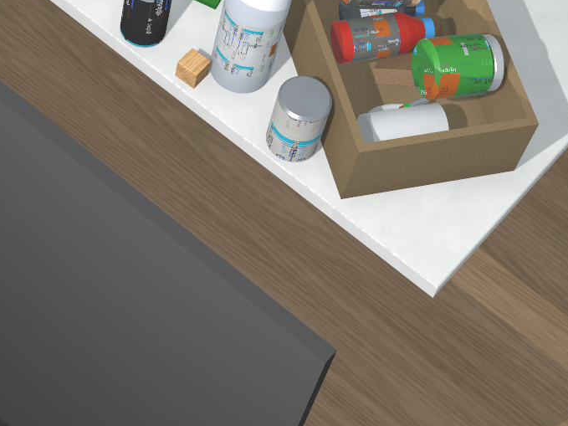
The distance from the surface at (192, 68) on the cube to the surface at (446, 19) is 0.41 metres.
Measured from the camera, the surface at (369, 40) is 2.42 metres away.
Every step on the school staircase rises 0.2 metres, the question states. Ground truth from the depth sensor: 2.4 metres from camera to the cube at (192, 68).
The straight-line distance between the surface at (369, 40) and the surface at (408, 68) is 0.07 metres.
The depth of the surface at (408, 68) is 2.41 metres.
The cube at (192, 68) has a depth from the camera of 2.4 metres.
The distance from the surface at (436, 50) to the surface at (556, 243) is 1 metre.
